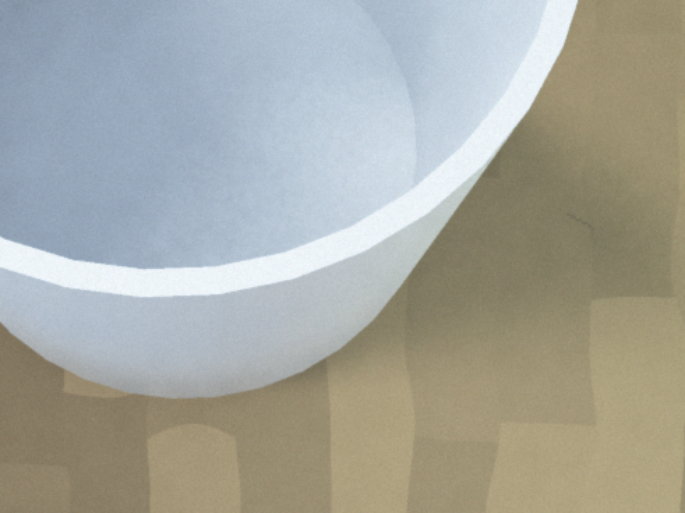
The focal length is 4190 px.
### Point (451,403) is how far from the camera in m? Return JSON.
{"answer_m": 0.518}

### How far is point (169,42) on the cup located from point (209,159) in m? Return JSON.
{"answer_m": 0.016}

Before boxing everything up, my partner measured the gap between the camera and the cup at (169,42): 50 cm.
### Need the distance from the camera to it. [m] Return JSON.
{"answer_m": 0.5}

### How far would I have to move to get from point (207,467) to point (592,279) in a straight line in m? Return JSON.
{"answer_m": 0.051}

